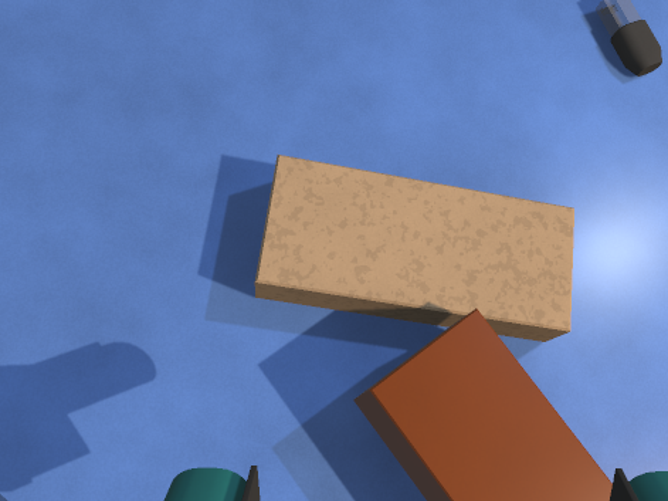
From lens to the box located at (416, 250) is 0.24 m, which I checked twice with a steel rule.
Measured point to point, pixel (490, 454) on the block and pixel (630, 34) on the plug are 0.21 m apart.
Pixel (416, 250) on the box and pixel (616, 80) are 0.15 m apart.
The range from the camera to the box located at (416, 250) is 0.24 m.
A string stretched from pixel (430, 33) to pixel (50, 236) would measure 0.19 m.
